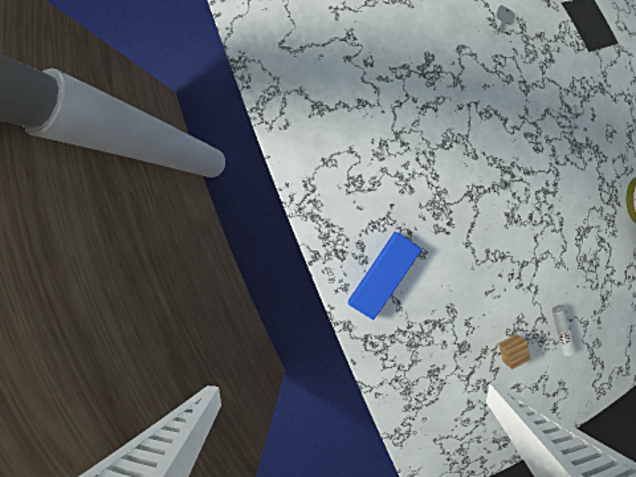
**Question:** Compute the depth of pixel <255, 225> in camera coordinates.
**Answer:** Depth: 1.031 m.

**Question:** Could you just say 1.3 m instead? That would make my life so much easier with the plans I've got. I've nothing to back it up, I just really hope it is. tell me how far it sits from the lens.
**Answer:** I'd say 1.031 m.

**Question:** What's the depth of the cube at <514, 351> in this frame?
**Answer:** The cube at <514, 351> sits about 0.314 m away.

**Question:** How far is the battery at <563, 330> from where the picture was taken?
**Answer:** It's roughly 0.319 m from the lens.

